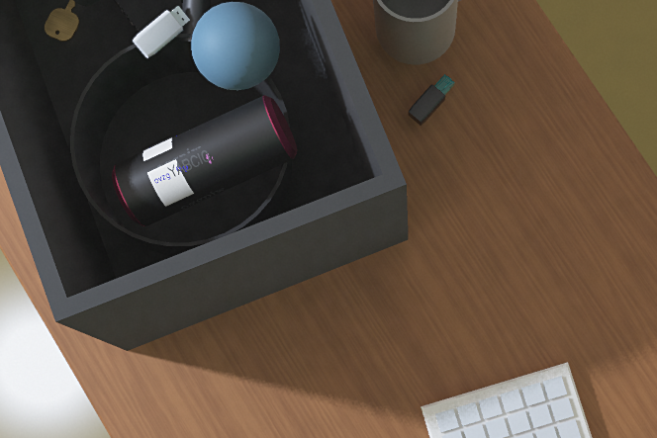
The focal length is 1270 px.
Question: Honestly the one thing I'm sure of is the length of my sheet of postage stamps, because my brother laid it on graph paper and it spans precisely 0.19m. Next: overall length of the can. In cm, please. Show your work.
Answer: Depth ≈ 95.2 cm
Endpoints: (120, 199), (286, 123)
Size in pixels = sqrt((286 - 120)^2 + (199 - 123)^2) = 183 px
Real size = depth * size in pixels / focal length = 95.2 * 183 / 1270 = 13.7 cm
